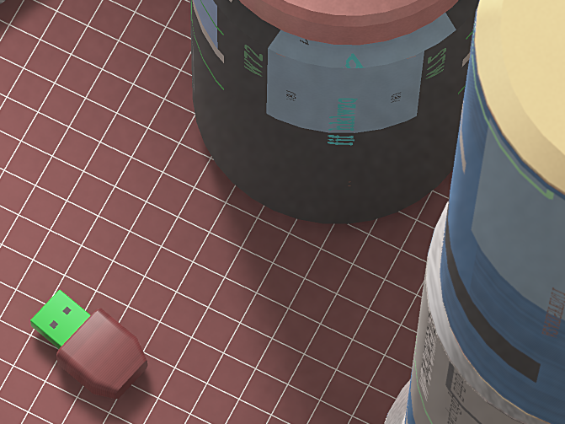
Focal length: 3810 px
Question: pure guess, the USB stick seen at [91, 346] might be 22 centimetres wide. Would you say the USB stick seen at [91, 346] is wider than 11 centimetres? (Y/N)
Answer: N.

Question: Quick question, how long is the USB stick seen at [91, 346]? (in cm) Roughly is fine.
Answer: Looks like 3 centimetres.

